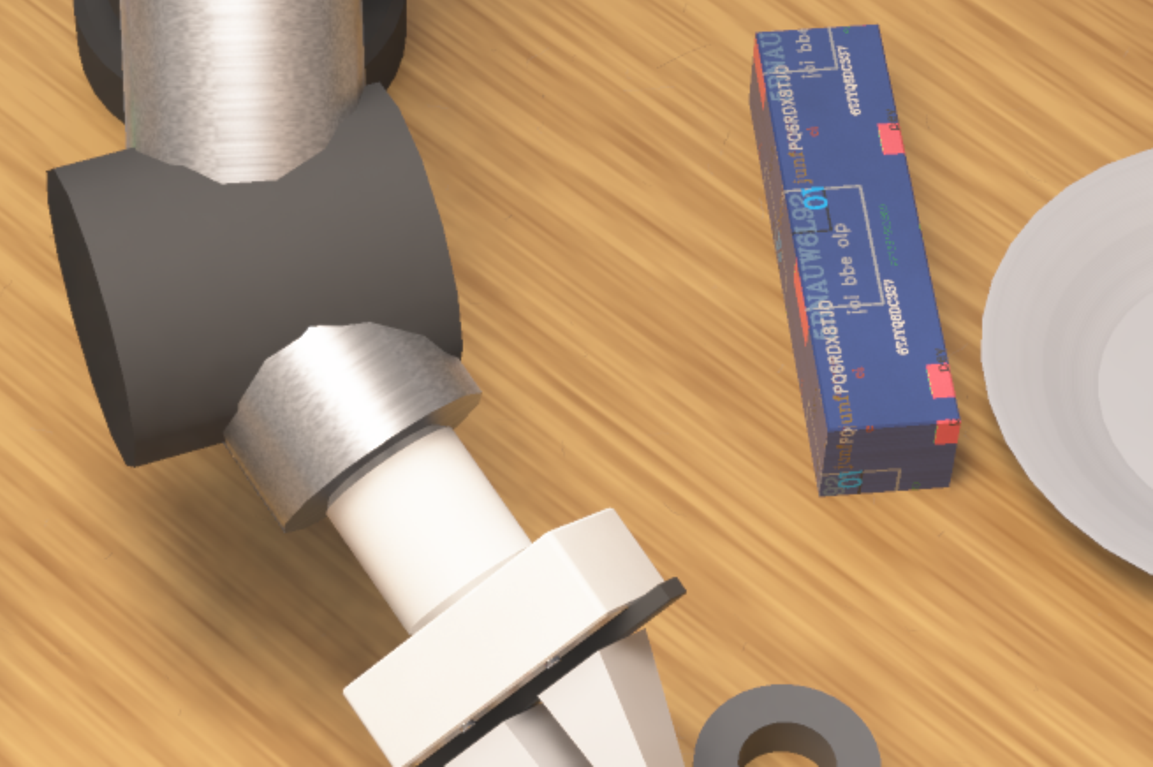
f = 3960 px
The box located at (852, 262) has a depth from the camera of 1.37 metres.
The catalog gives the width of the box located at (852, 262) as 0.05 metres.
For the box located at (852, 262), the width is 0.05 metres.
